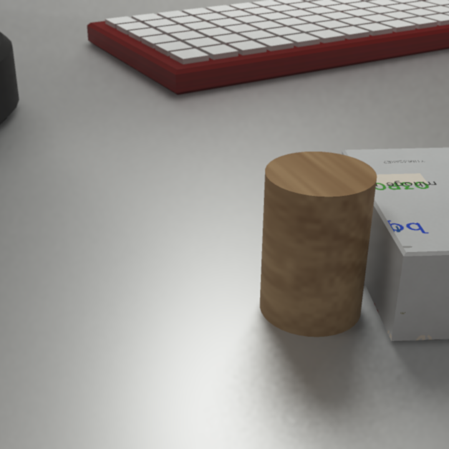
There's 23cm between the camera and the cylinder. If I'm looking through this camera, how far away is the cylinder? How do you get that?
Depth ~ 23.0 cm, as given
So the depth is 23.0 cm.
